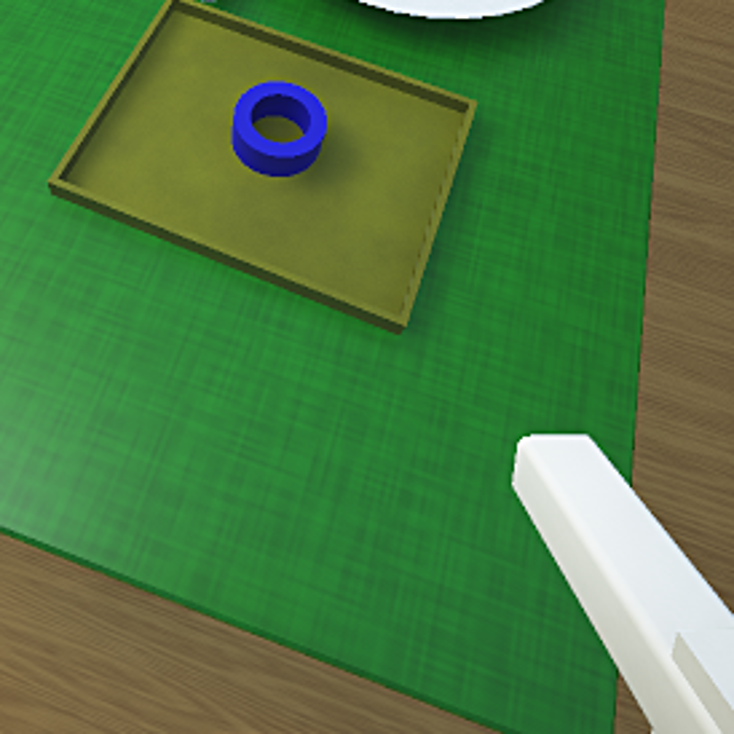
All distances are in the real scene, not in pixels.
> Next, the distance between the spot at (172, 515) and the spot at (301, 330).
Roughly 10.3 cm
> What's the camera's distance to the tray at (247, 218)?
Roughly 36.6 cm
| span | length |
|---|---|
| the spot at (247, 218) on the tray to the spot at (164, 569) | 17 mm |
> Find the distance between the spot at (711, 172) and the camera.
Roughly 163.1 cm
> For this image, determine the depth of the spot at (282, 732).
Roughly 111.4 cm
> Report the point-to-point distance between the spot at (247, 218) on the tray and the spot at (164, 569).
I think there's been a mix-up: it looks like 16.8 cm, not 17 mm.
